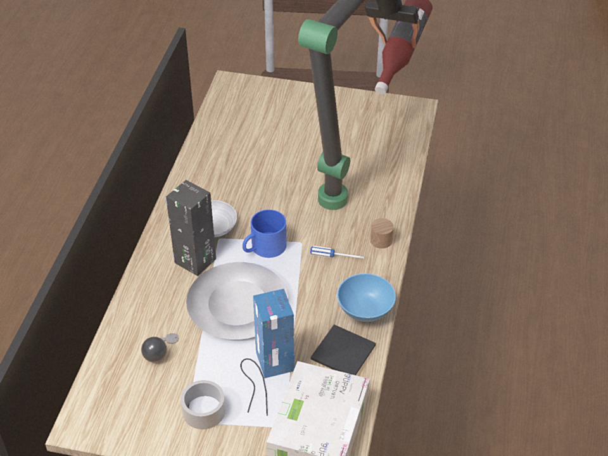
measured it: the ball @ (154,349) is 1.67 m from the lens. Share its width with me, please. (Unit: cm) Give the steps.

Distance ≈ 167.0 cm (given)
Edges: (145, 358), (163, 340)
Span in the image = √((163 - 145)² + (358 - 340)²) = 25 px
Focal length ≈ 1010 px
True span = distance · span in the image / focal length = 167.0 · 25 / 1010 = 4.1 cm
